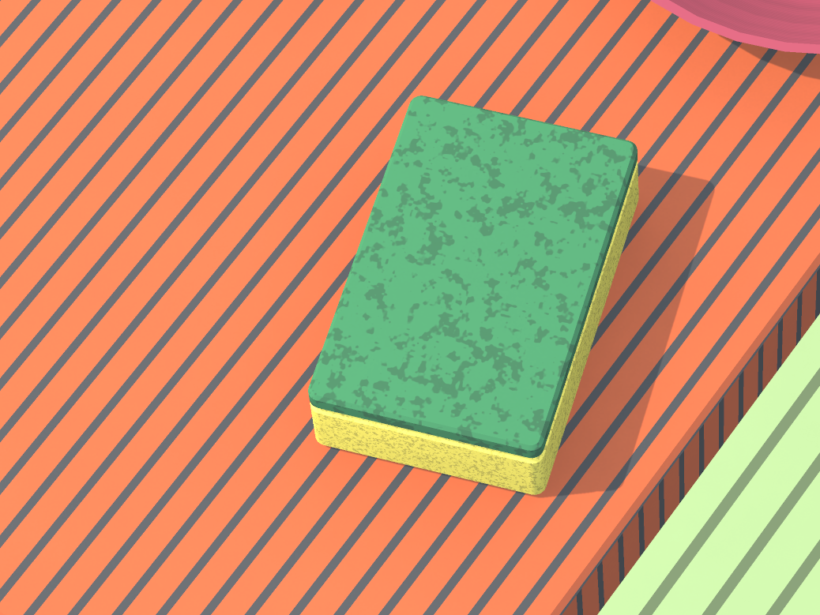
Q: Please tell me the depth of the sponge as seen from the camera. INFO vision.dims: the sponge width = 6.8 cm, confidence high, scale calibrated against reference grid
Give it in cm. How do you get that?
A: Actual size ≈ 6.8 cm, as given
Edge pixels: (356, 254), (596, 331)
Size in the image = sqrt((596 - 356)^2 + (331 - 254)^2) = 252 px
Focal length ≈ 4330 px
Distance = focal length * actual size / size in the image = 4330 * 6.8 / 252 = 116.8 cm
